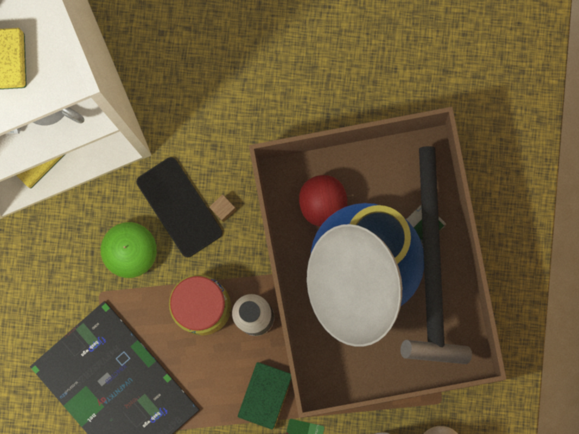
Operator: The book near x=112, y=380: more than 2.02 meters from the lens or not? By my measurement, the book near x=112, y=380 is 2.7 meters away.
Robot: yes
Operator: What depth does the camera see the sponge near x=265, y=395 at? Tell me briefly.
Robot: Depth: 2.67 meters.
